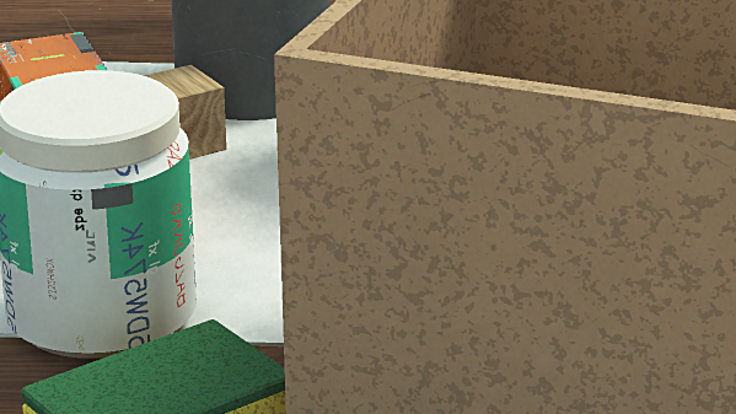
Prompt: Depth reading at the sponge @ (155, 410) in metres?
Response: around 0.842 m

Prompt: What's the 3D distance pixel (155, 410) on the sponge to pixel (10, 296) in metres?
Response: around 0.119 m

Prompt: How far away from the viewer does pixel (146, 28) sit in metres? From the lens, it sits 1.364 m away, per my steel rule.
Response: 1.364 m

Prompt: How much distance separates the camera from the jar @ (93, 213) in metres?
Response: around 0.957 m

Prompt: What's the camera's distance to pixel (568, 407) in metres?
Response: around 0.852 m

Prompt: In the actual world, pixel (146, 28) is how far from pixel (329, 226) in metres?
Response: around 0.533 m

